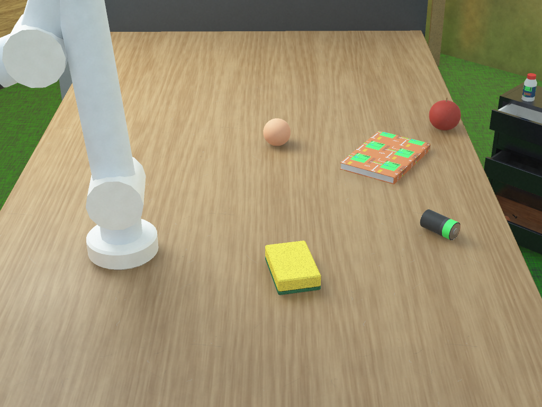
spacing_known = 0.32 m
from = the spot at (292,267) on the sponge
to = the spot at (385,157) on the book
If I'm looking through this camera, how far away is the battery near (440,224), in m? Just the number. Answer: 1.02
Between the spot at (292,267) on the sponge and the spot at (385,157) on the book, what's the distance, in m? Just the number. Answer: 0.32
